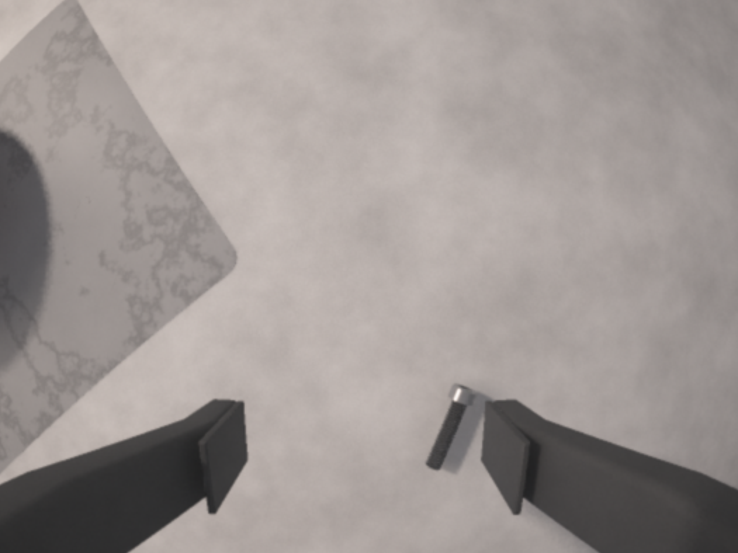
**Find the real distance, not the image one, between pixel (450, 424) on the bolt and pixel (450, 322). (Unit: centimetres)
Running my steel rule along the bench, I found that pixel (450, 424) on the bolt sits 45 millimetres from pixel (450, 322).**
4.5

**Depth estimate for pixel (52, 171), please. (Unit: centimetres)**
18.6

